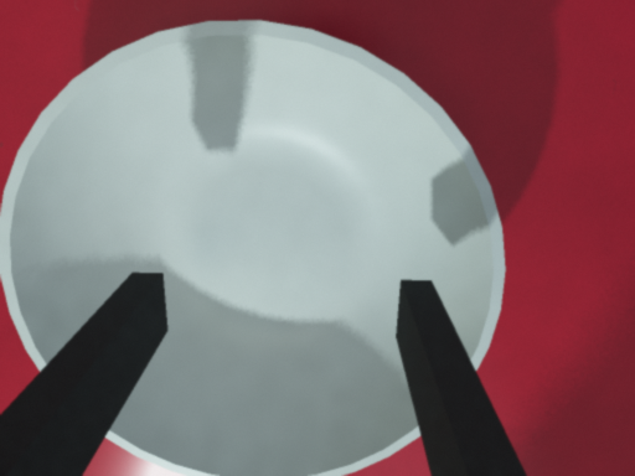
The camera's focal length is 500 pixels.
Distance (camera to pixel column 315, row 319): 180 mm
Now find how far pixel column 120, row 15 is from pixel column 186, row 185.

around 54 mm

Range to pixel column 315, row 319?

180 mm

